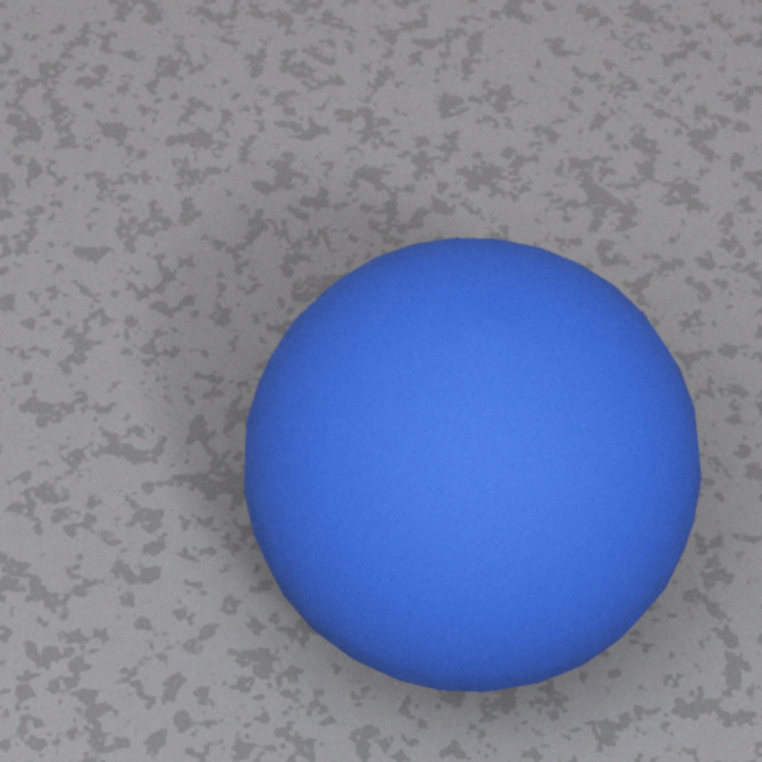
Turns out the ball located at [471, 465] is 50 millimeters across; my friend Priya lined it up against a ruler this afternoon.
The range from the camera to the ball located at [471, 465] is 241 millimeters.
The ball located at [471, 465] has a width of 50 millimeters.
